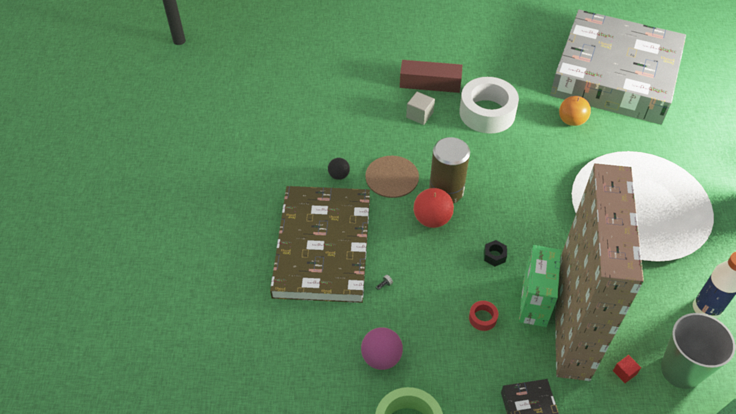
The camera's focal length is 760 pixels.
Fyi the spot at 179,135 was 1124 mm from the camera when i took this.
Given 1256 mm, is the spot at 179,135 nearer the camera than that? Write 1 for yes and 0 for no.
1
